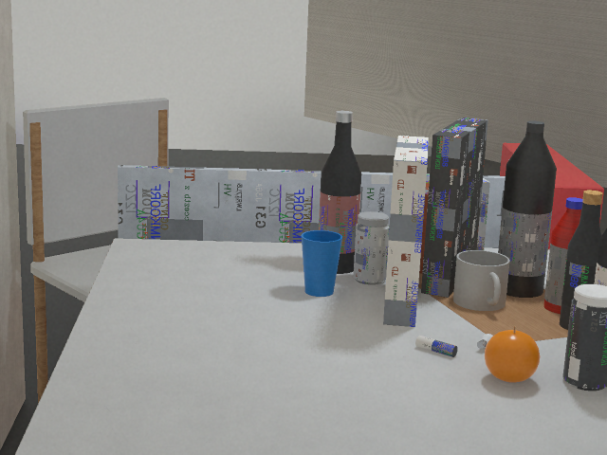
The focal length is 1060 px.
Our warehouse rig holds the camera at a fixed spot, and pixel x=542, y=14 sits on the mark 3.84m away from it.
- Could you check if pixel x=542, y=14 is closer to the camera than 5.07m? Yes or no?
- yes
